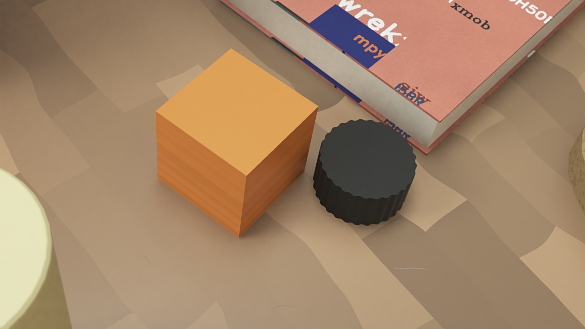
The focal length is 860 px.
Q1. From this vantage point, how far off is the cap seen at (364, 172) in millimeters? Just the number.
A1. 266

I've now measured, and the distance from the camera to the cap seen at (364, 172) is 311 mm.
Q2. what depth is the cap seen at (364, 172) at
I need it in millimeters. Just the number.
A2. 311

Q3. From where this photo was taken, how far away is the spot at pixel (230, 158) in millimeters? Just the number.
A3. 281

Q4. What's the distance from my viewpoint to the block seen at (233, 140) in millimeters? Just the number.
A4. 286

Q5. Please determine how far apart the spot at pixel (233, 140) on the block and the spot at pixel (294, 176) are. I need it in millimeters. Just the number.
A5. 44

